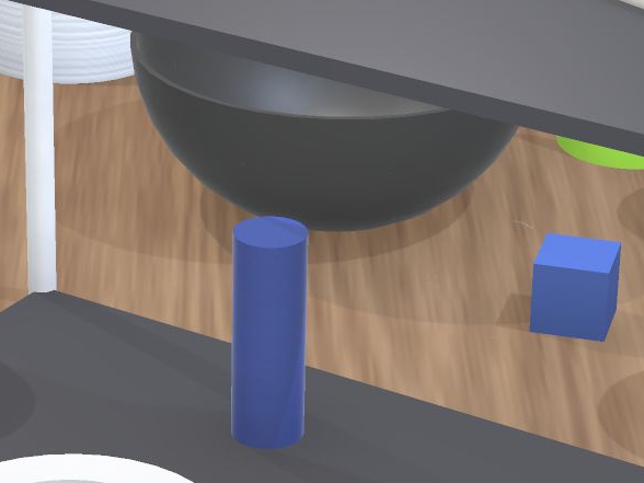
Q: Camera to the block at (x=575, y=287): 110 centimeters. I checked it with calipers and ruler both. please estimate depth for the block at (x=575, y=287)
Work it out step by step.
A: Distance ≈ 110.0 cm (your figure)
No estimate is needed, so the answer is 110.0 cm.
